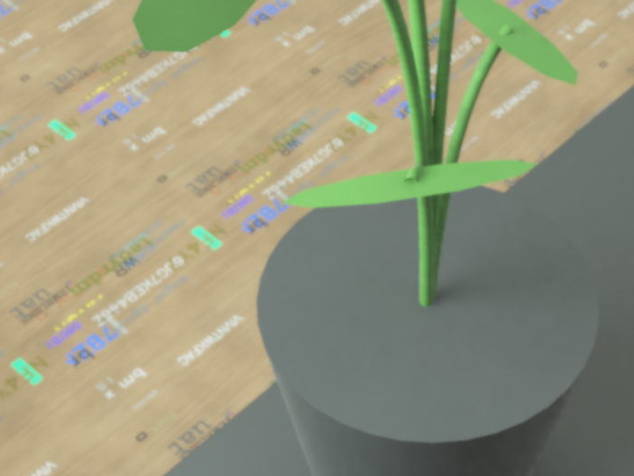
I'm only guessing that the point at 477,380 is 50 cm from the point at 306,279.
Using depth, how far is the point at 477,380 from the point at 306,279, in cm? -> ~7.1 cm
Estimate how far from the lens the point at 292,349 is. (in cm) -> ~49 cm
